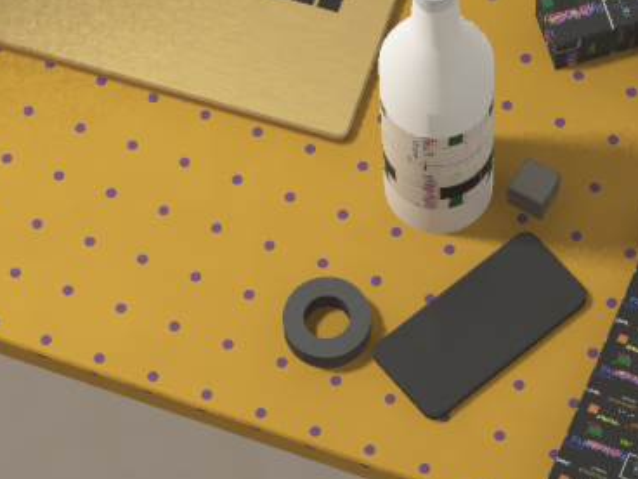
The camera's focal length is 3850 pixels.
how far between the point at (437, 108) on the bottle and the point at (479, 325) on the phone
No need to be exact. 0.2 m
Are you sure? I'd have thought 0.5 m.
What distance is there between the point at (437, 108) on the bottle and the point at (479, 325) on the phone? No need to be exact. 0.2 m
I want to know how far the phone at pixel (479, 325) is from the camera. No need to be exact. 2.6 m
